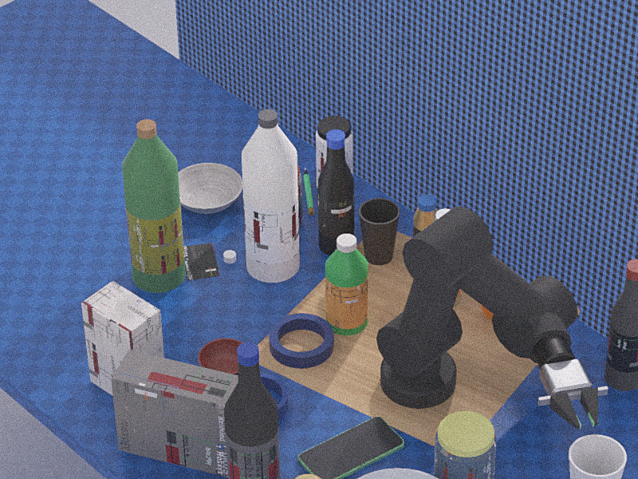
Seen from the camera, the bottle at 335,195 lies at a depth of 3.3 metres.
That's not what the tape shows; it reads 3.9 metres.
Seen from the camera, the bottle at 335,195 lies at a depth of 3.9 metres.
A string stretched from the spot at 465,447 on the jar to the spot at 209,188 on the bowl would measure 1 metre.
